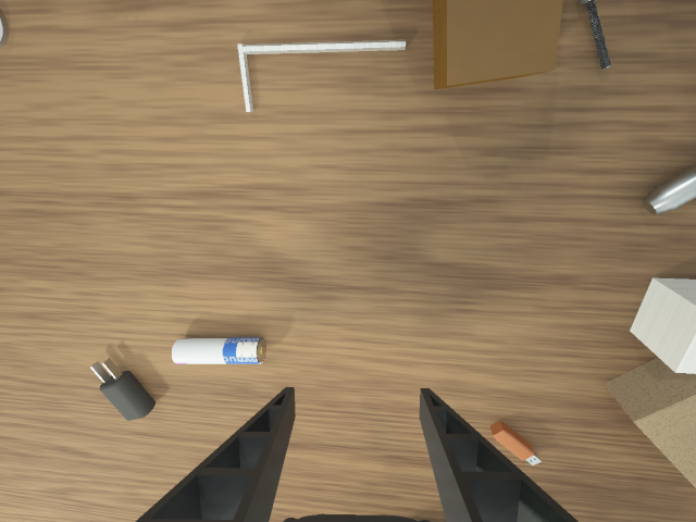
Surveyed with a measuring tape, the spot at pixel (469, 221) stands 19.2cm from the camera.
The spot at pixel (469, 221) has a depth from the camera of 19.2cm.
